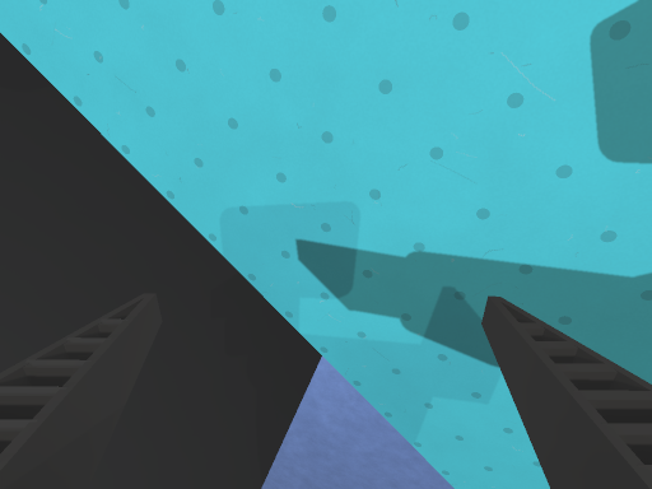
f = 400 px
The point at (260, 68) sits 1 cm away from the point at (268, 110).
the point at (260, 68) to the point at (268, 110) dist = 1 cm.
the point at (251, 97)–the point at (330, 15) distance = 2.8 cm.
